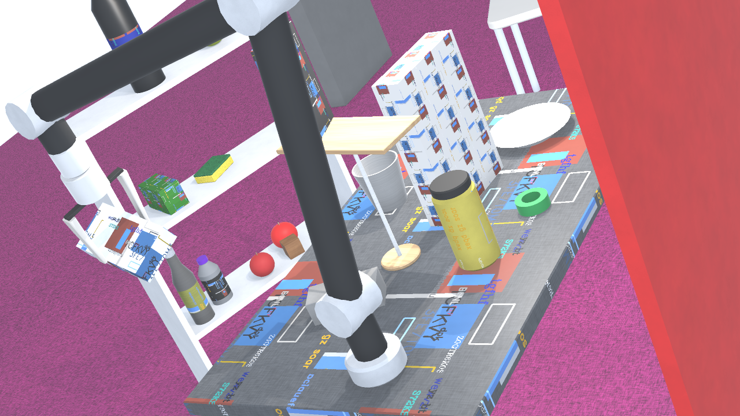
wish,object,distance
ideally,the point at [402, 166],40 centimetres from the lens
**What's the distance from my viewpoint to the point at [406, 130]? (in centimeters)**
About 165 cm

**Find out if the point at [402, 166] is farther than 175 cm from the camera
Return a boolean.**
True

